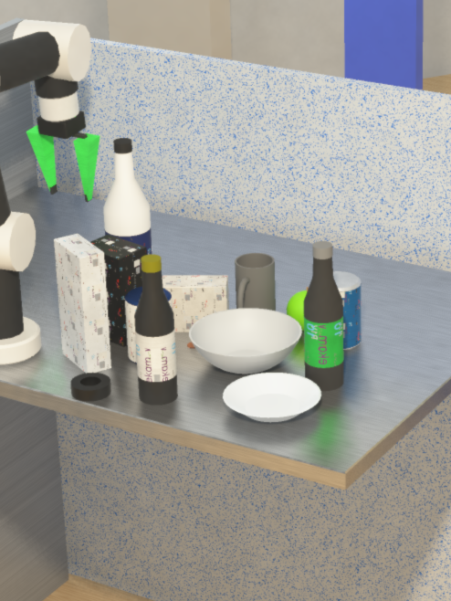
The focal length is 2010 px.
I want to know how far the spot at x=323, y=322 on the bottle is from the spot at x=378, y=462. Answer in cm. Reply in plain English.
The Euclidean distance from the spot at x=323, y=322 on the bottle to the spot at x=378, y=462 measures 79 cm.
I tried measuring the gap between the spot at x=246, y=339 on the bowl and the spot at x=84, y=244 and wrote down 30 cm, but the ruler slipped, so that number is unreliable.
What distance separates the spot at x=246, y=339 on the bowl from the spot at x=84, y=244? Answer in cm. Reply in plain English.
The vector from the spot at x=246, y=339 on the bowl to the spot at x=84, y=244 has a length of 31 cm.
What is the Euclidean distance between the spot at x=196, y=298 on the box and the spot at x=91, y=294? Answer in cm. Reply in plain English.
Straight-line distance, the spot at x=196, y=298 on the box to the spot at x=91, y=294: 22 cm.
